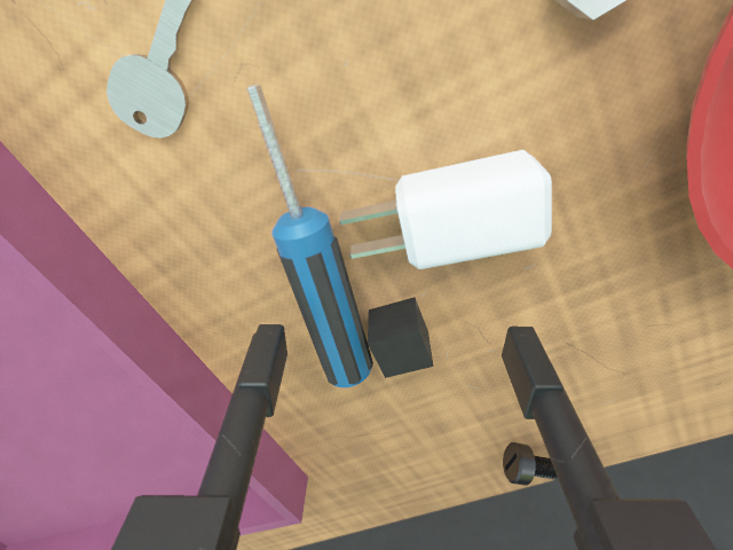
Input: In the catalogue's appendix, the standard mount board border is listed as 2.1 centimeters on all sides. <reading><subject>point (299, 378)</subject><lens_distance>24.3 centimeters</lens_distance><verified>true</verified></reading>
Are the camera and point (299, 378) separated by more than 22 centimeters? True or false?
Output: true
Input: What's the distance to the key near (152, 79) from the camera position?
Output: The camera is separated from the key near (152, 79) by 15.1 centimeters.
